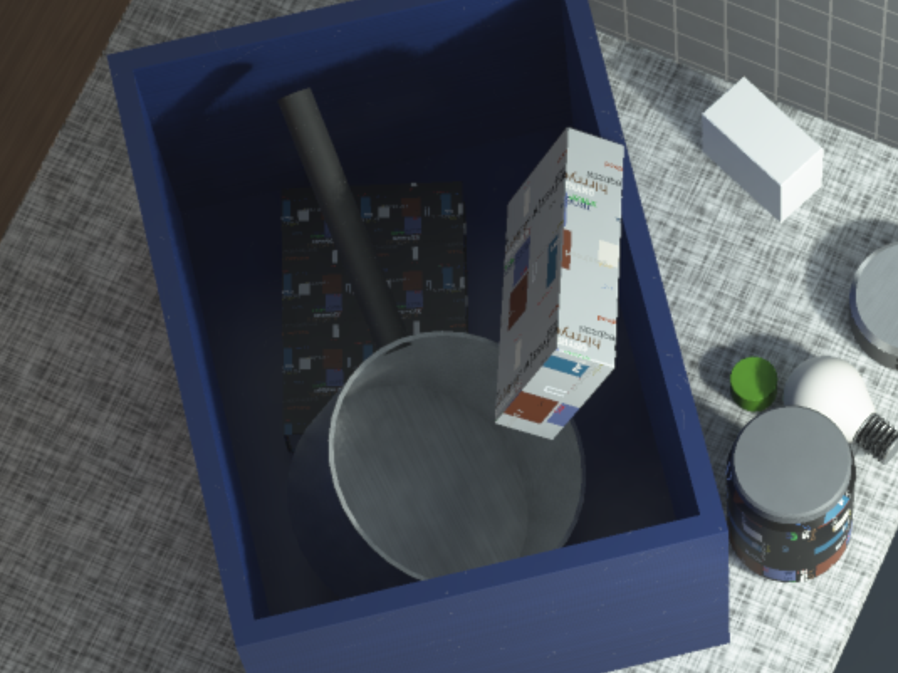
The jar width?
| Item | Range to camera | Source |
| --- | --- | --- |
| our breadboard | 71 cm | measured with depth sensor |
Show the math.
Depth ≈ 246.0 cm
Edge pixels: (727, 493), (853, 493)
Apparent span = 853 - 727 = 126 px
Focal length ≈ 3900 px
Actual span = depth · apparent span / focal length = 246.0 · 126 / 3900 = 7.9 cm
